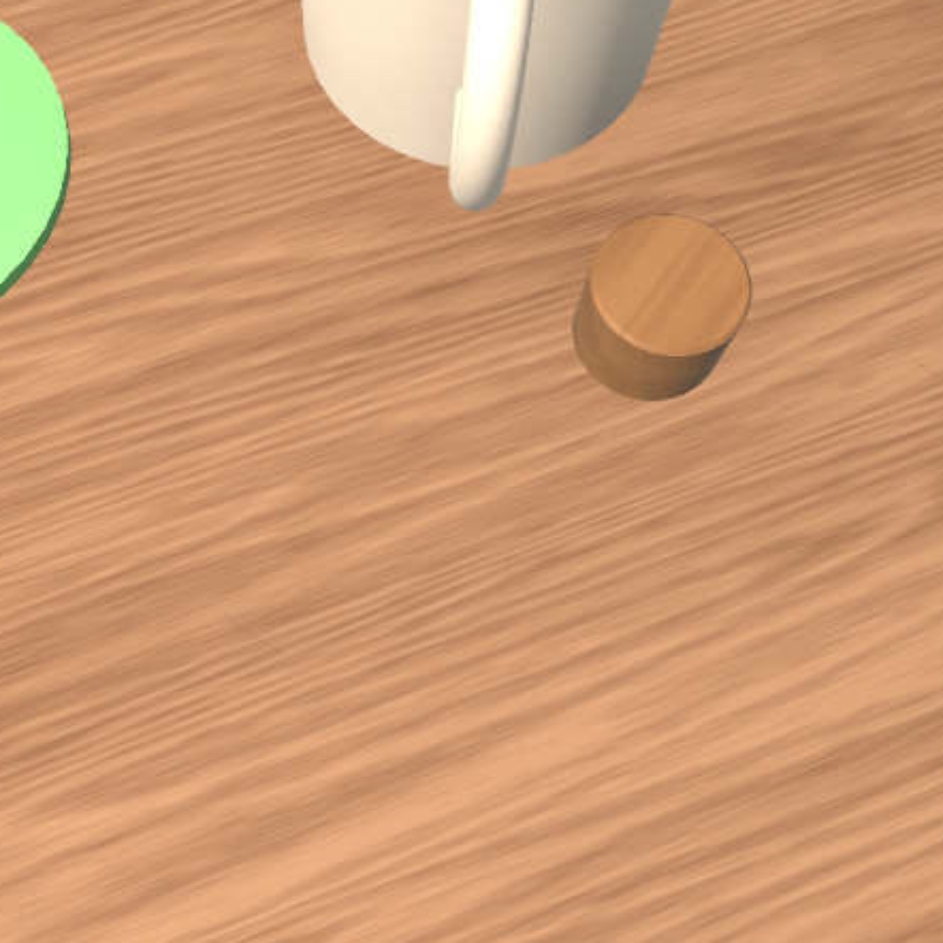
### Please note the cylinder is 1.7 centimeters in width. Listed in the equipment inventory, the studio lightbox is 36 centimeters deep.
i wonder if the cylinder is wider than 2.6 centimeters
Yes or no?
no

